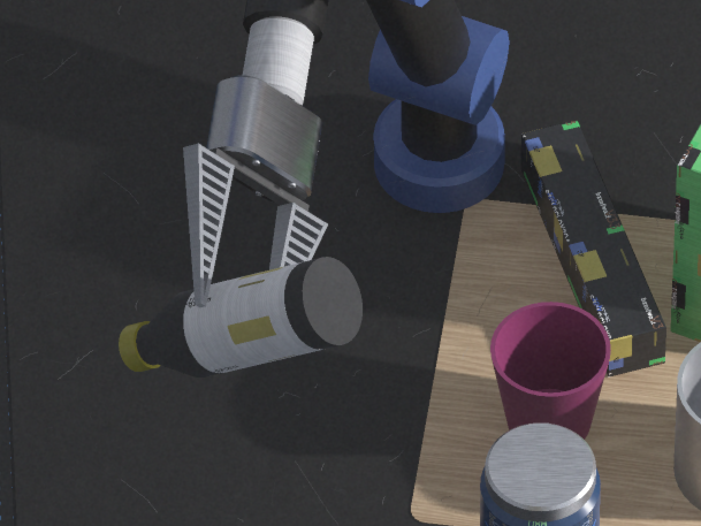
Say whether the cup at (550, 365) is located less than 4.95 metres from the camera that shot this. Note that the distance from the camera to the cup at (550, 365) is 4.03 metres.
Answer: Yes
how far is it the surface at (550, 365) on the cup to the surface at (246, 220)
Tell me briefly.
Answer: 0.22 metres
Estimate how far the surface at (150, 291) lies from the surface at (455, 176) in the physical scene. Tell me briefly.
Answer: I get 0.19 metres.
